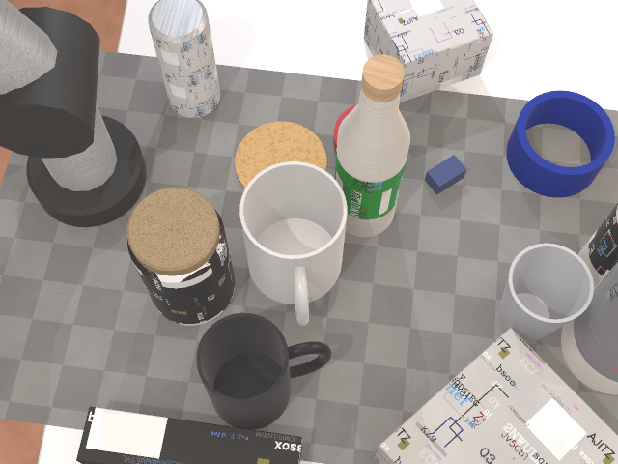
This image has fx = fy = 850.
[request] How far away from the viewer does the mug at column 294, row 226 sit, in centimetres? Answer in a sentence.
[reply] The mug at column 294, row 226 is at a depth of 82 centimetres.
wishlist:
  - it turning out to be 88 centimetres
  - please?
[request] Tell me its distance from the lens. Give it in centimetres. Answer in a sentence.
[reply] Measured from the camera, the mug at column 294, row 226 is 82 centimetres away.
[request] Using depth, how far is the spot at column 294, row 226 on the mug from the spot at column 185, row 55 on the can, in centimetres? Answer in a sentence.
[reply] Going straight from the spot at column 294, row 226 on the mug to the spot at column 185, row 55 on the can covers 19 centimetres.
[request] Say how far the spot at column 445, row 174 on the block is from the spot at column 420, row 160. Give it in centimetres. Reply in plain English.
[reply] Straight-line distance, the spot at column 445, row 174 on the block to the spot at column 420, row 160: 4 centimetres.
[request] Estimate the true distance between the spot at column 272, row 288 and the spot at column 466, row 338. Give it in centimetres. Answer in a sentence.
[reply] A straight line from the spot at column 272, row 288 to the spot at column 466, row 338 would be 18 centimetres long.
